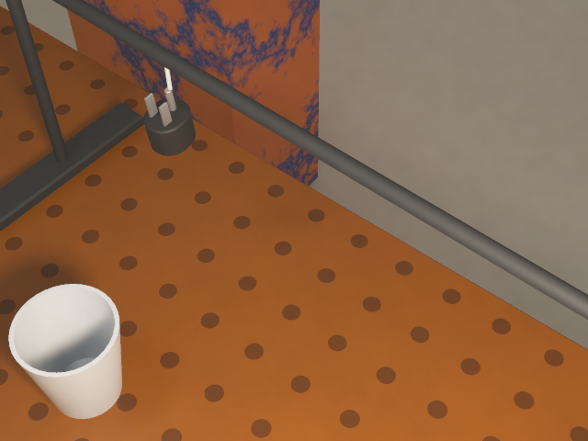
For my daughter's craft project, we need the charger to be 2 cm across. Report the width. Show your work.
Distance from the camera ≈ 56.5 cm
Edge pixels: (146, 129), (191, 115)
Size in the image = √((191 − 146)² + (129 − 115)²) = 47 px
Focal length ≈ 890 px
Physical size = distance from the camera × size in the image ÷ focal length = 56.5 × 47 ÷ 890 = 3.0 cm
